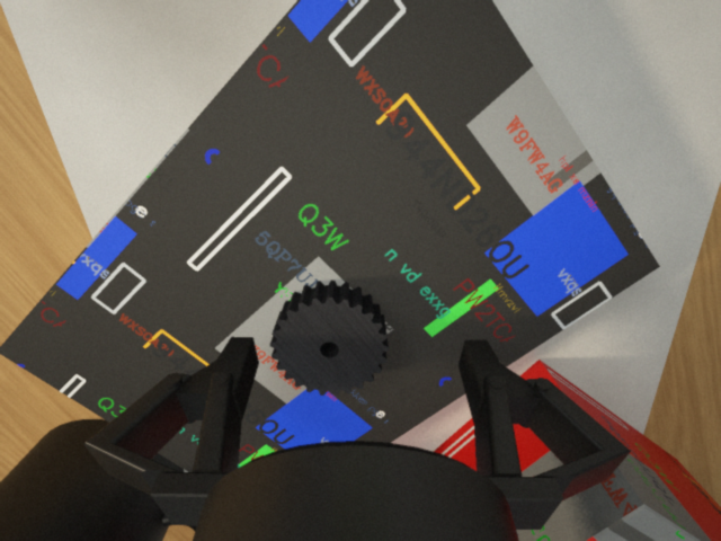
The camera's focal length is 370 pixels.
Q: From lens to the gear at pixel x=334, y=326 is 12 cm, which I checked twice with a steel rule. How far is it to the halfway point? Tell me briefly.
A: It works out to 6 cm.
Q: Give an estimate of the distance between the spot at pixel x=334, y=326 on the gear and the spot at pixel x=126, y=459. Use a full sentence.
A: From the spot at pixel x=334, y=326 on the gear to the spot at pixel x=126, y=459 it is 6.2 cm.
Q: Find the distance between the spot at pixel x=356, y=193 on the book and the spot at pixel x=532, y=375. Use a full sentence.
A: In the real scene, the spot at pixel x=356, y=193 on the book and the spot at pixel x=532, y=375 are separated by 12.3 cm, point to point.
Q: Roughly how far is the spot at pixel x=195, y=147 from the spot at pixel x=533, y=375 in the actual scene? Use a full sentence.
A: The vector from the spot at pixel x=195, y=147 to the spot at pixel x=533, y=375 has a length of 16.7 cm.
